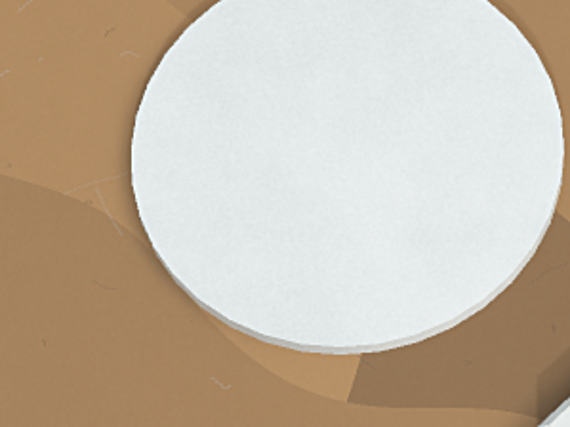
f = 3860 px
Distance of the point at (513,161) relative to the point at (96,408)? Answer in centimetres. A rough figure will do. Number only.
10
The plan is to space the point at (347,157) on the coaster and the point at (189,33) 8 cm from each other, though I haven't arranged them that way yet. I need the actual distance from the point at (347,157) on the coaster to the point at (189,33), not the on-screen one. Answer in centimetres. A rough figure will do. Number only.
5
